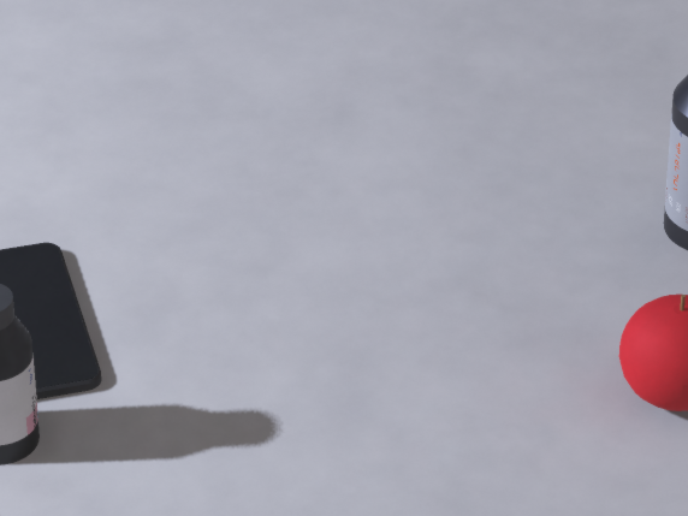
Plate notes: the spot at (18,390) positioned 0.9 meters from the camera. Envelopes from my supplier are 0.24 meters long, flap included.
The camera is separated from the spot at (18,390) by 0.9 meters.
